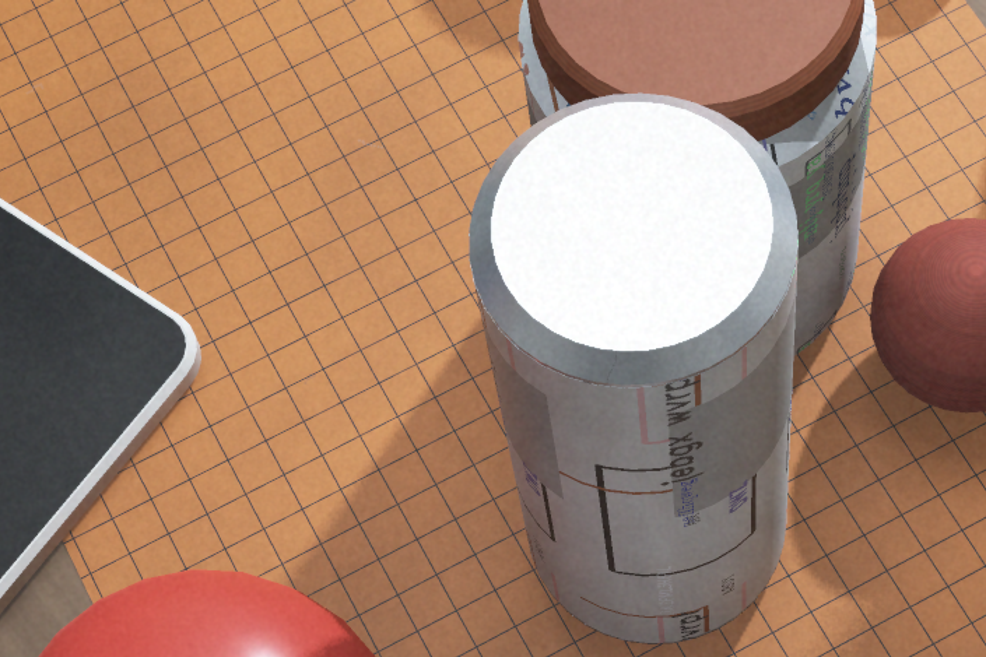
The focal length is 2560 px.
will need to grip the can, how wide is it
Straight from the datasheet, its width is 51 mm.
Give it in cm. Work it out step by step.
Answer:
Actual span ≈ 5.1 cm (given)
So the width is 5.1 cm.
